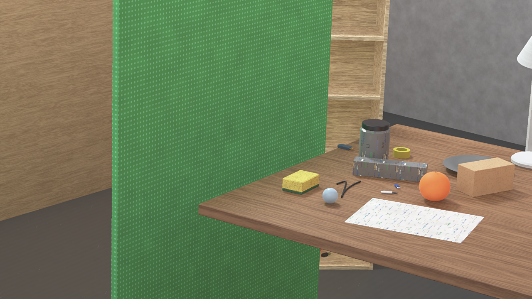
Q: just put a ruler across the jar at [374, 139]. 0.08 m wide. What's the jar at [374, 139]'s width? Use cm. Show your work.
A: True size ≈ 8.0 cm (from the question)
So the width is 8.0 cm.
